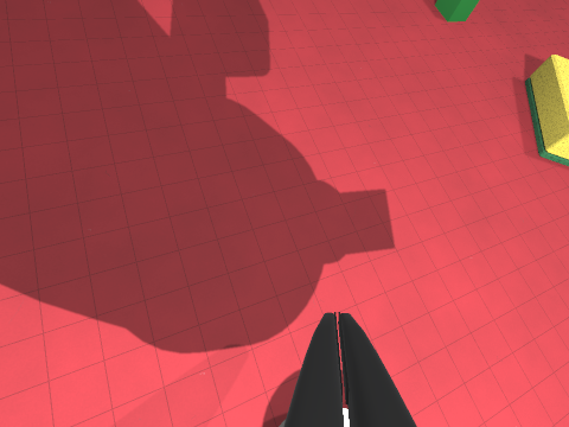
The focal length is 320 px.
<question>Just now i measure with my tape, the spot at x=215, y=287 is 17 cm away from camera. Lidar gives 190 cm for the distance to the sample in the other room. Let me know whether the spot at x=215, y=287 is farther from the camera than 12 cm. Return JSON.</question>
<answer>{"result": true}</answer>
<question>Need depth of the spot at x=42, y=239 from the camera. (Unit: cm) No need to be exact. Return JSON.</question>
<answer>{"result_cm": 17}</answer>
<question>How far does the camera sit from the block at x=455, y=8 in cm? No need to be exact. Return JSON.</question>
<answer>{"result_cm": 31}</answer>
